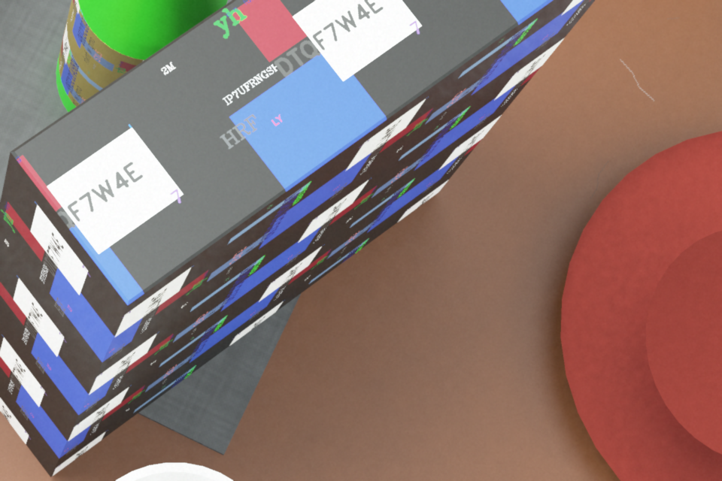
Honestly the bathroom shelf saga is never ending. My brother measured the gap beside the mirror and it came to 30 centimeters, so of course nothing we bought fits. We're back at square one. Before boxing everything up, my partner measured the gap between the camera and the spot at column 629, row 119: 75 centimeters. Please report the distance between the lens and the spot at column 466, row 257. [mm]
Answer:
729 mm
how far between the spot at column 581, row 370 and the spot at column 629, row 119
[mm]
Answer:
83 mm
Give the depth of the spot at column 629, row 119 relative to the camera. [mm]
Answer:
750 mm
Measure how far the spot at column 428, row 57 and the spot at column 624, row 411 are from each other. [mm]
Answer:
231 mm
